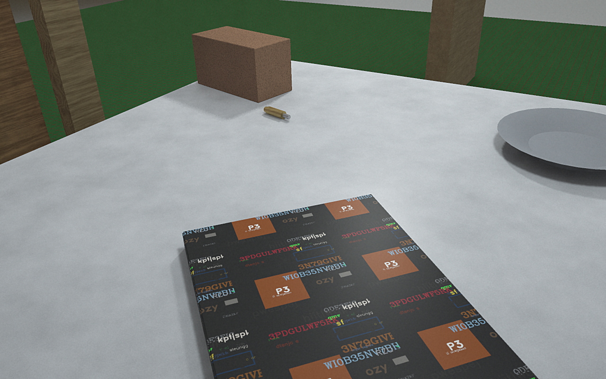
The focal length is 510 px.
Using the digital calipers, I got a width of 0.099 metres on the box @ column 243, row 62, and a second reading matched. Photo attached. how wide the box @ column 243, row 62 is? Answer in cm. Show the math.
Actual span = 9.9 cm (as stated)
No estimate is needed, so the answer is 9.9 cm.
